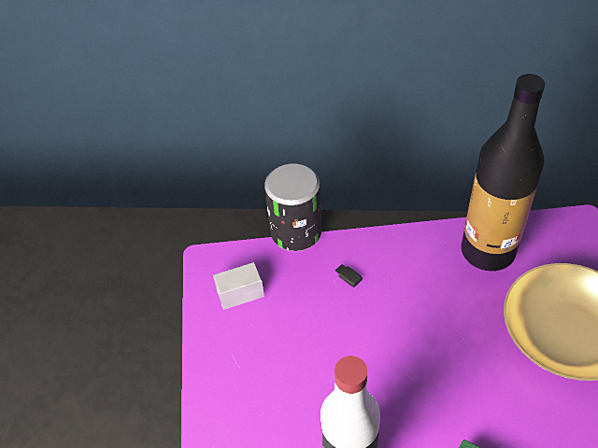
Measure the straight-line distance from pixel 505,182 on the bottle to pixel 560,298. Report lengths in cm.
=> Around 20.3 cm, point to point.
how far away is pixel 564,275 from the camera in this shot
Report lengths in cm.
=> Around 96.7 cm.
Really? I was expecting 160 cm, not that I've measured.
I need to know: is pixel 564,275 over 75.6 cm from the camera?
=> Yes.
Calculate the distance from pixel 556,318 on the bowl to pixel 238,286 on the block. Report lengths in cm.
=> Straight line: 41.5 cm.
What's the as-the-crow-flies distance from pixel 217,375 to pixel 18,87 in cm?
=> About 73.6 cm apart.
